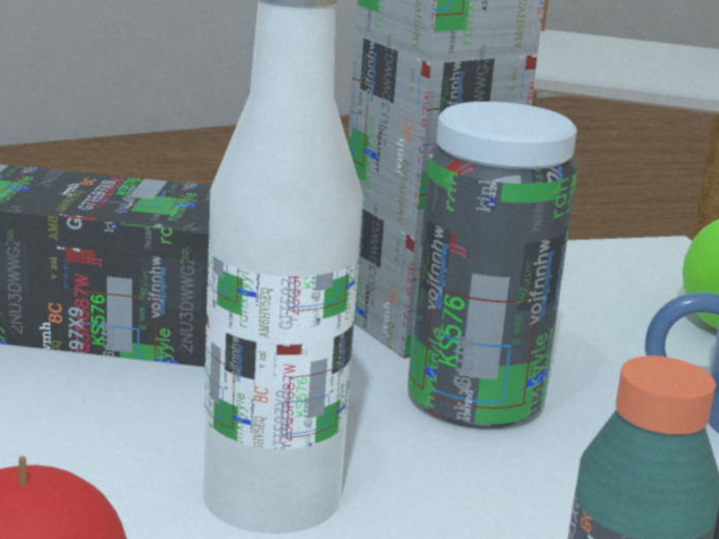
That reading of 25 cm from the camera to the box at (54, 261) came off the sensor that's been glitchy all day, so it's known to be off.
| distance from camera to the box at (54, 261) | 64 cm. |
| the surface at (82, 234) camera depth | 64 cm. |
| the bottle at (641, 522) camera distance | 41 cm. |
